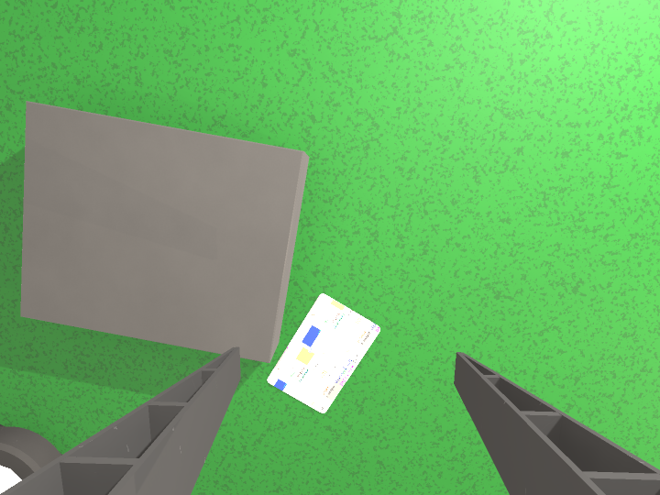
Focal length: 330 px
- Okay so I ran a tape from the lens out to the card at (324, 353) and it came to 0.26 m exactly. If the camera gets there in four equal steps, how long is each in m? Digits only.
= 0.065
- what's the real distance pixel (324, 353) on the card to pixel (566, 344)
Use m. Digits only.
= 0.186
